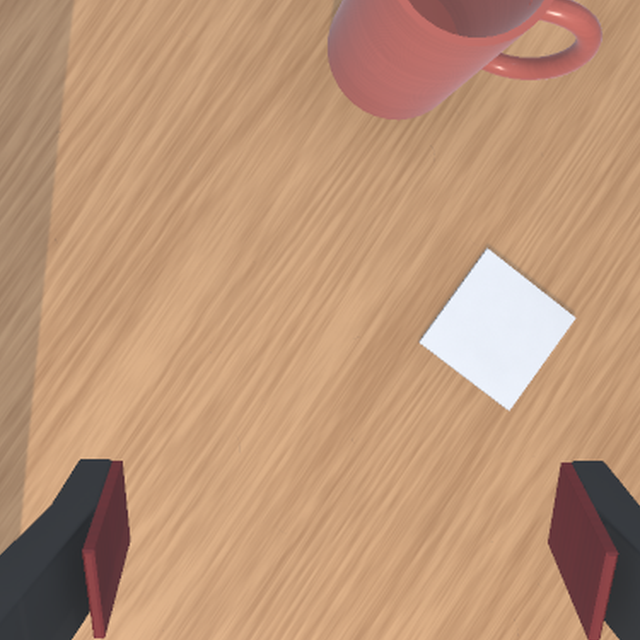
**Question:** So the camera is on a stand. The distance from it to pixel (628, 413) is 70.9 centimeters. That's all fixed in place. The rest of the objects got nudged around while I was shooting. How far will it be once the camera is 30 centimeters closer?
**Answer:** 40.9 centimeters.

